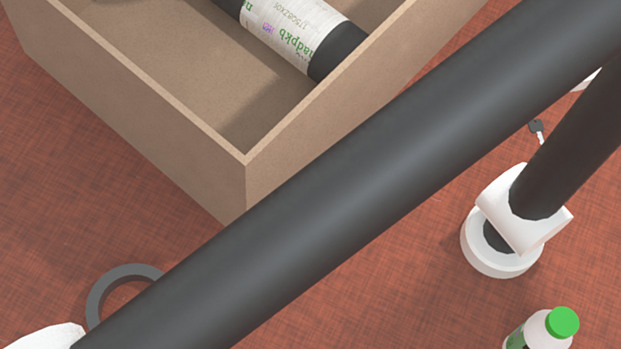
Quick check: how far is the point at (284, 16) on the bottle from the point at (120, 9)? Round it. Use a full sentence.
The direct distance between the point at (284, 16) on the bottle and the point at (120, 9) works out to 24 cm.
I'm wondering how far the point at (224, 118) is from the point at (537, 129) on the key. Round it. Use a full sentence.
The vector from the point at (537, 129) on the key to the point at (224, 118) has a length of 40 cm.
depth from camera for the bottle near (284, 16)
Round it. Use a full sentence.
The bottle near (284, 16) is at a depth of 99 cm.
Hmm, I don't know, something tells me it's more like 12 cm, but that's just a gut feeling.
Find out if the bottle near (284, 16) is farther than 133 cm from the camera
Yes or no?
no
